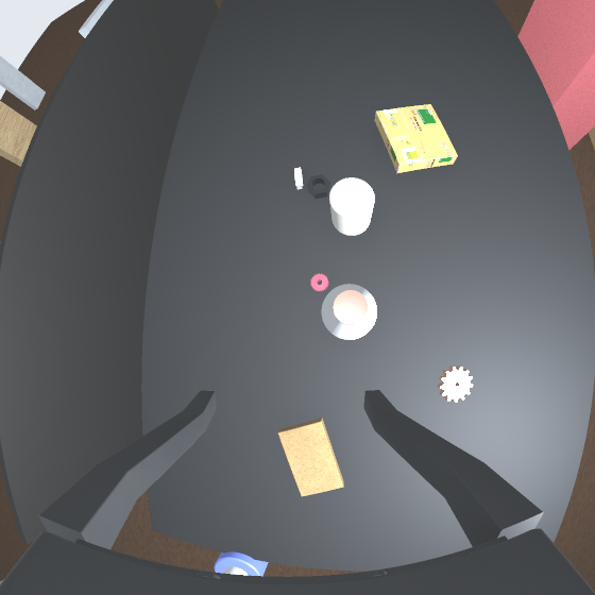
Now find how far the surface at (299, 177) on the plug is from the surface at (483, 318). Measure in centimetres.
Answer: 36
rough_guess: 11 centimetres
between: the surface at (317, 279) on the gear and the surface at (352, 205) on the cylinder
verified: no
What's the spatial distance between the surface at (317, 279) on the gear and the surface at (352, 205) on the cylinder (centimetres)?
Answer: 11.8
